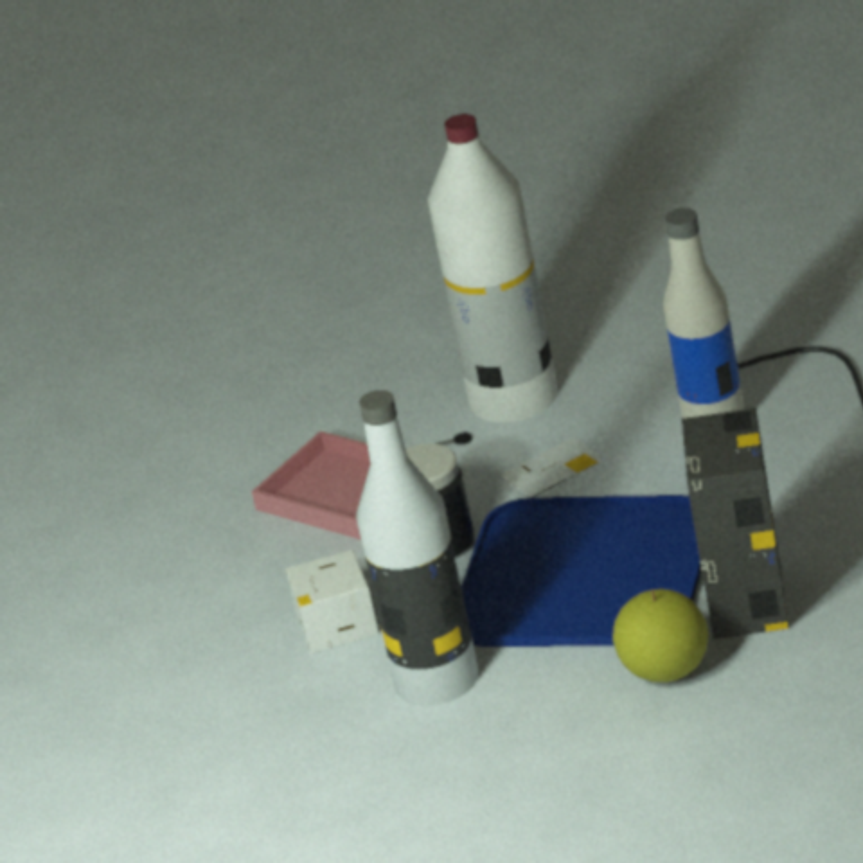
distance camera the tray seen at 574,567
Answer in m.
3.9 m
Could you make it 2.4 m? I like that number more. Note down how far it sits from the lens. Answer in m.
3.9 m
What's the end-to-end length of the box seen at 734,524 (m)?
0.2 m
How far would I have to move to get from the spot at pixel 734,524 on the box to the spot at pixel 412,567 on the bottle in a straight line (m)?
0.3 m
